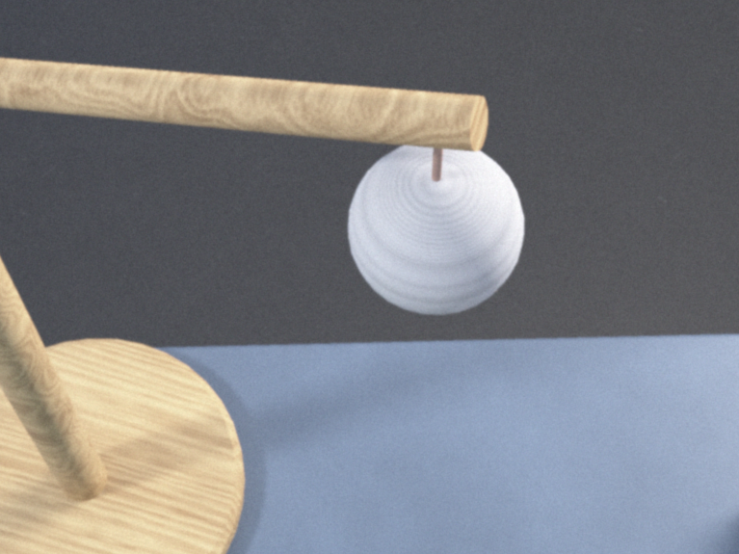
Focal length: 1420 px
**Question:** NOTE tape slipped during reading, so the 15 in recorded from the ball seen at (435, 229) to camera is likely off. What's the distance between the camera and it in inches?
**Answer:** 12 in

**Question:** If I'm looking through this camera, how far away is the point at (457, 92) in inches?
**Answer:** 66 in

